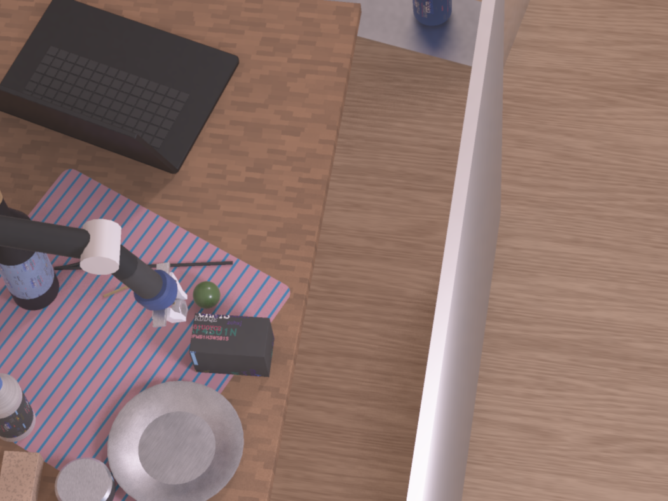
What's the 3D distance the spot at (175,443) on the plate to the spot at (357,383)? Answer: 0.83 m.
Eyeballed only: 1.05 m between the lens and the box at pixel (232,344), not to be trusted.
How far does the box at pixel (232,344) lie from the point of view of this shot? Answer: 2.66 m.
